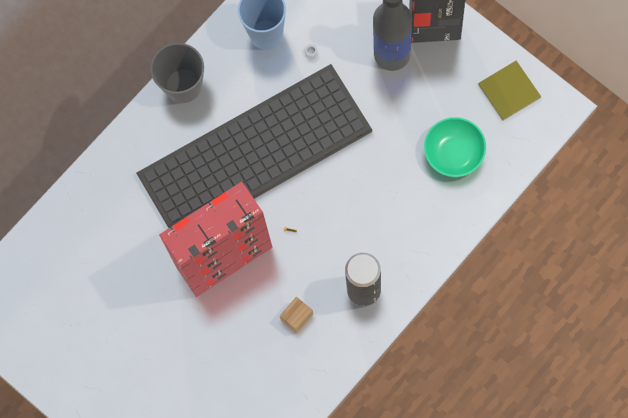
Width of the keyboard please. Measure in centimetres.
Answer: 13 centimeters, roughly.
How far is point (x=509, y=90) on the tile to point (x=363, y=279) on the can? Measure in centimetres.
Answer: That's roughly 43 centimeters.
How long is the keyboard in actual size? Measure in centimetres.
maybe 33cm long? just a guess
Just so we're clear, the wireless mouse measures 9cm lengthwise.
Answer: Looks like 36 centimeters.
